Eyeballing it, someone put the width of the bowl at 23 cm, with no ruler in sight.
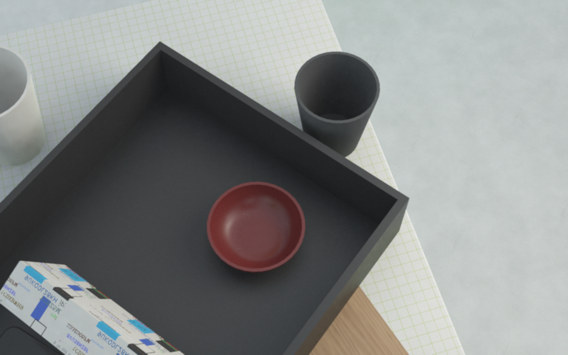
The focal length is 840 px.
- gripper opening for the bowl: 9.4 cm
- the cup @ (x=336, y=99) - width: 8.1 cm
